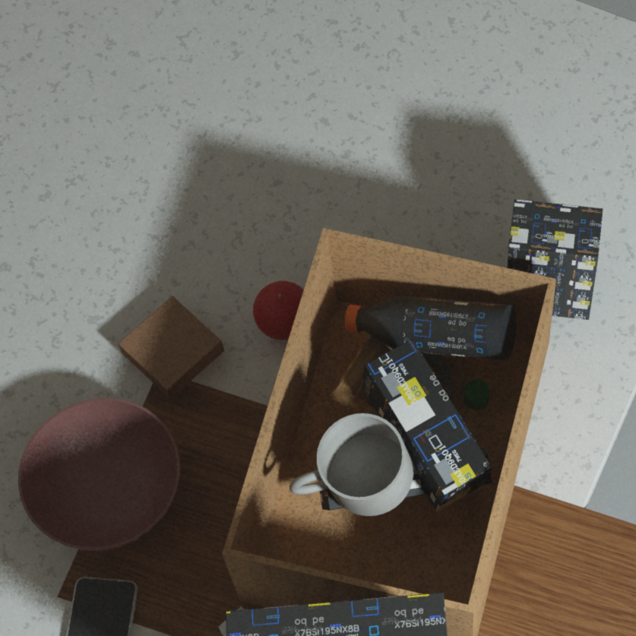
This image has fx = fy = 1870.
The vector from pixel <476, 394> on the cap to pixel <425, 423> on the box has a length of 0.17 meters.
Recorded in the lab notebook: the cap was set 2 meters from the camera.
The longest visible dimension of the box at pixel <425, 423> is 0.16 meters.
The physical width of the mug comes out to 0.1 meters.
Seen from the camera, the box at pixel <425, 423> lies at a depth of 1.85 meters.
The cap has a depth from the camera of 2 meters.
